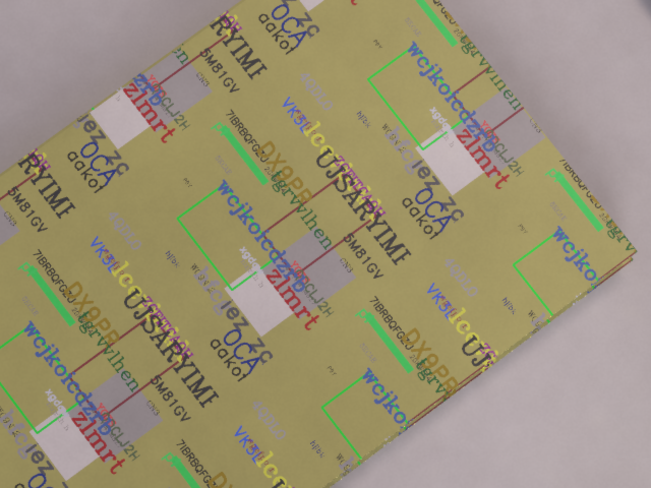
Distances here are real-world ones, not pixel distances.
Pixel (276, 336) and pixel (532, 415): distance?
3.1 in.
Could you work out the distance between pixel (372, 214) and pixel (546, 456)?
3.4 in.
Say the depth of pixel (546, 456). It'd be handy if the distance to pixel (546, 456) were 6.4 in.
38.8 in.
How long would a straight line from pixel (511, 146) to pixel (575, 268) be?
1.6 in.
